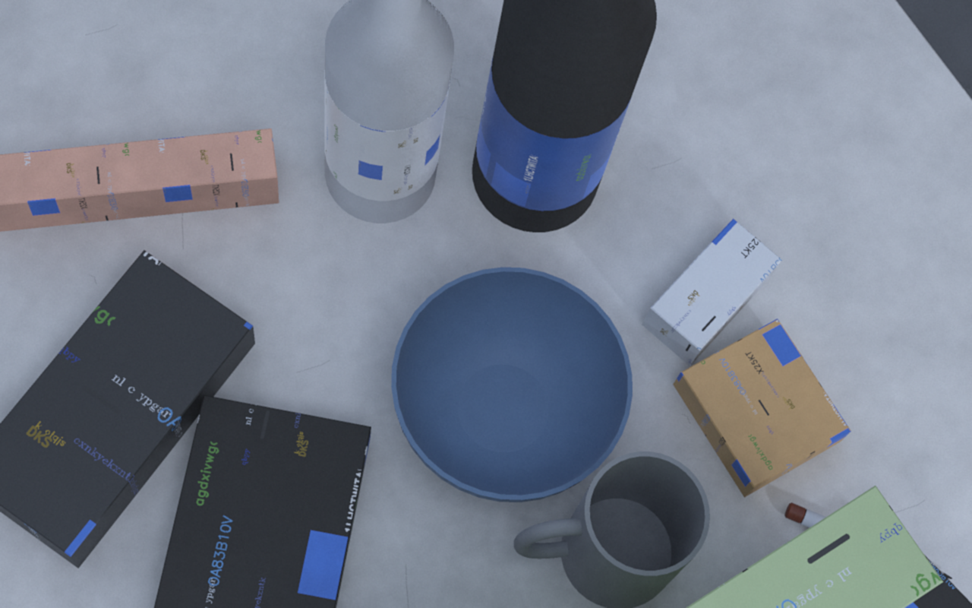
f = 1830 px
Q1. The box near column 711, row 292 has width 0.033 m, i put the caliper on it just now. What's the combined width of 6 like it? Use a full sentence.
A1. Going by the figure you gave, it's 0.198 m.

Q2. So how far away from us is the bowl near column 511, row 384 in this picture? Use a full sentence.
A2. The distance from the camera to the bowl near column 511, row 384 is 0.894 m.

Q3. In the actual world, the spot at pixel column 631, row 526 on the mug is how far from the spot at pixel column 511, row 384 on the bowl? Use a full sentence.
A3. The spot at pixel column 631, row 526 on the mug and the spot at pixel column 511, row 384 on the bowl are 0.09 m apart.

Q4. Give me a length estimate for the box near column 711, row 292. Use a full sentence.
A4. The overall length of the box near column 711, row 292 works out to 0.07 m.

